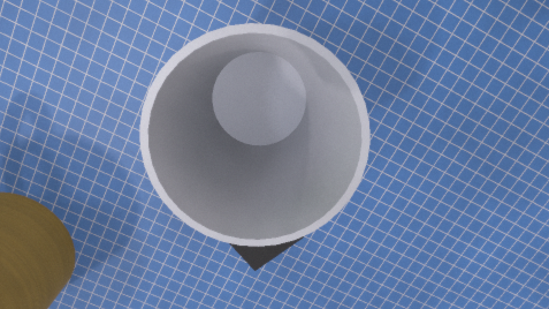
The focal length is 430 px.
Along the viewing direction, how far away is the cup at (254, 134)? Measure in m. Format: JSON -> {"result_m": 0.245}
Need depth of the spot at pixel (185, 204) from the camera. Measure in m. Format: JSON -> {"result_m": 0.167}
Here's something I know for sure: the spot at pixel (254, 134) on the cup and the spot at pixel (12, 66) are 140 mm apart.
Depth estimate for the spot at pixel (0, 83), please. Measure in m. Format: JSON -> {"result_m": 0.24}
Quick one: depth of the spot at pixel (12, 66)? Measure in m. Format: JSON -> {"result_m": 0.237}
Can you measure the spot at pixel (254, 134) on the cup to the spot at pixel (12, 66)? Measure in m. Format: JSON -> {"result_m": 0.14}
